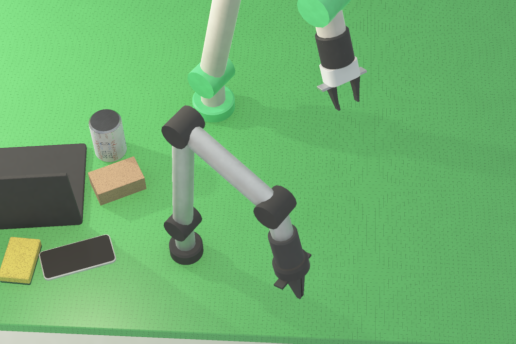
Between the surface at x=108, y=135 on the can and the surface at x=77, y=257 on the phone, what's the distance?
0.29 m
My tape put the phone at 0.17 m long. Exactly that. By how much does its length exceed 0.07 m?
0.1 m
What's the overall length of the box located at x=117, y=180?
0.12 m
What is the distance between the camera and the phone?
2.51 m
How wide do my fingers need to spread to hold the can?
0.08 m
